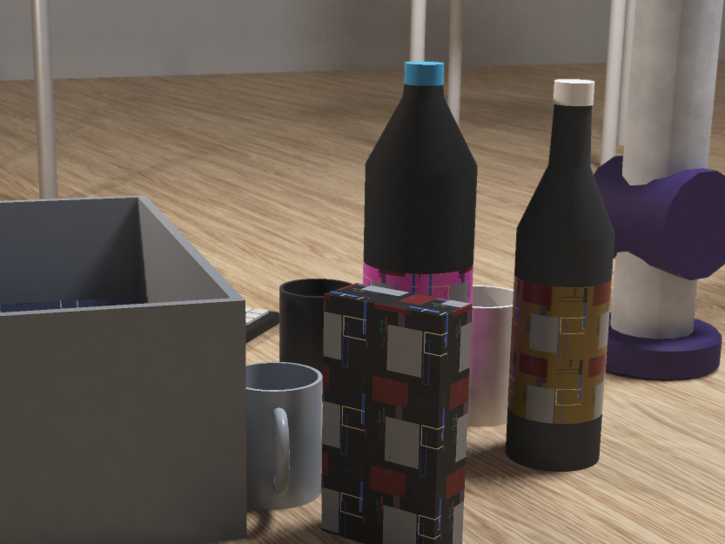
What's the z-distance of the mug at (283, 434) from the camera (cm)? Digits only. 91.3
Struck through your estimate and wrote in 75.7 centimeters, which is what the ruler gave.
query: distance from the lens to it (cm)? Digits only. 75.7
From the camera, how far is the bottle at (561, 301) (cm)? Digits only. 83.6
